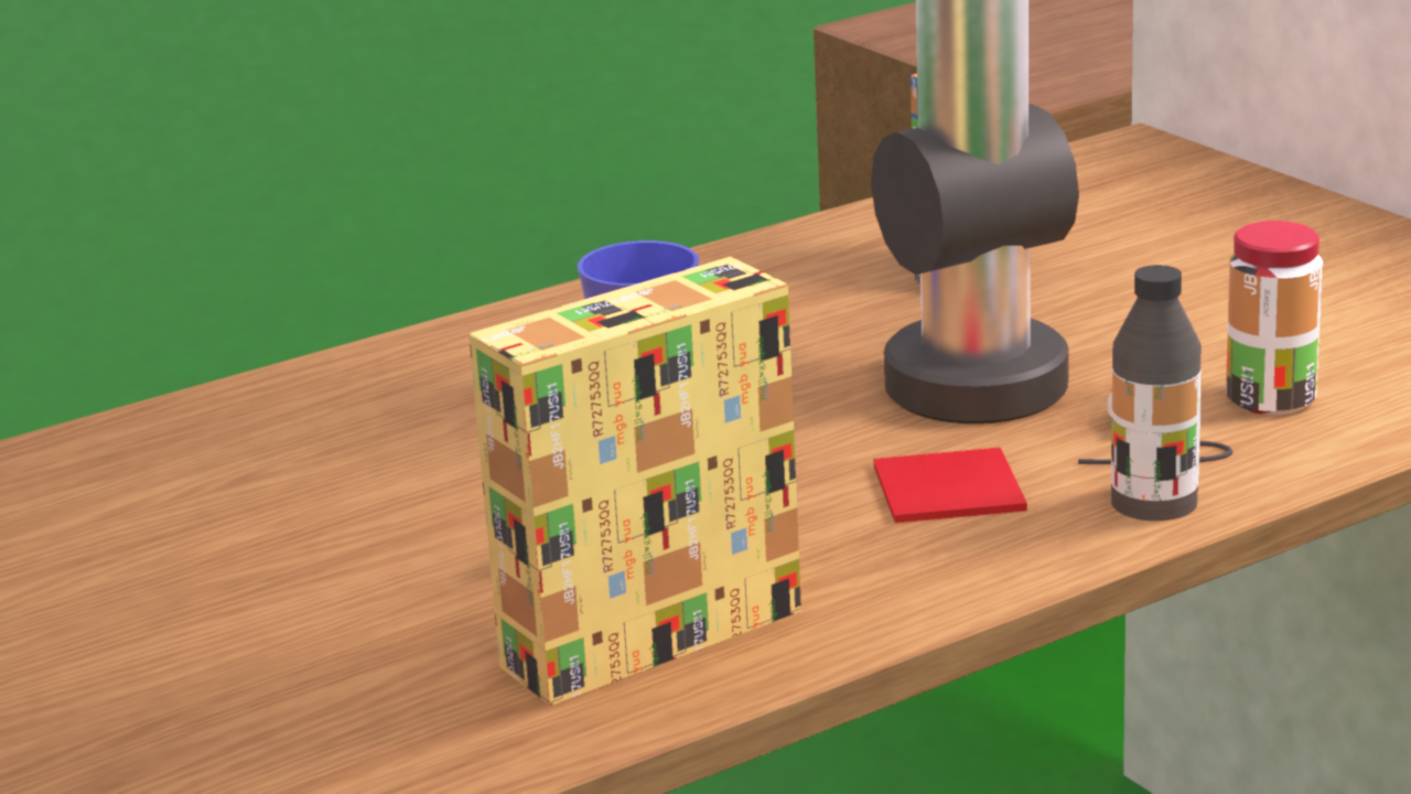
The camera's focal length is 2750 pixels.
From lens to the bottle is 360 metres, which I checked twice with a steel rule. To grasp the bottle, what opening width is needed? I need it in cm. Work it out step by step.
360 metres can't be right, so I'll go by the picture.
Distance from the camera ≈ 177.7 cm
Edges: (1113, 392), (1200, 393)
Size in the image = √((1200 - 1113)² + (393 - 392)²) = 87 px
True size = distance from the camera × size in the image / focal length = 177.7 × 87 / 2750 = 5.6 cm
